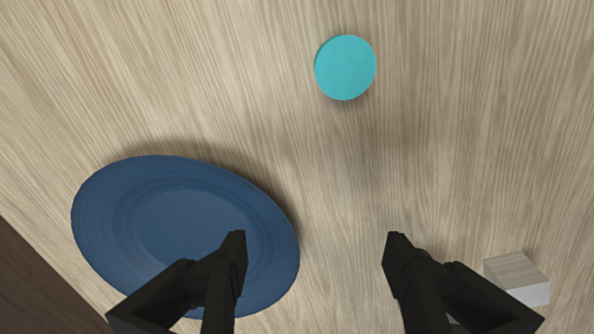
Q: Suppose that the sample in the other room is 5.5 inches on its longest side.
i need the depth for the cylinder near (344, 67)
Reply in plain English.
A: Depth: 5.6 inches.
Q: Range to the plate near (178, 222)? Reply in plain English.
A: Around 9.1 inches.
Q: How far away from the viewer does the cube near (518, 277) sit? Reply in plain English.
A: About 8.7 inches.
